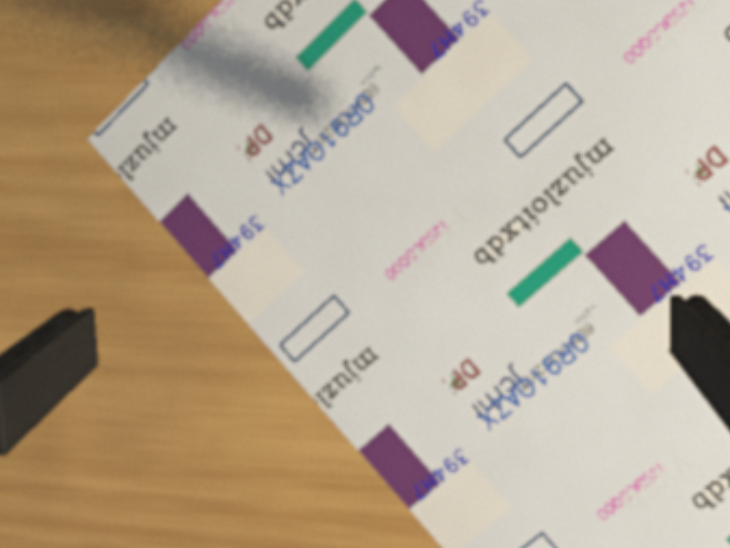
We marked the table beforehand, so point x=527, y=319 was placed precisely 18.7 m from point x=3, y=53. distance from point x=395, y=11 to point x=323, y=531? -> Estimated: 16.3 centimetres.
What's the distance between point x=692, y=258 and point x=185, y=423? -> Approximately 16.7 centimetres.
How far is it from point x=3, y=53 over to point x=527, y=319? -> About 18.7 centimetres, going by the photo. Is 18.7 m a typo?
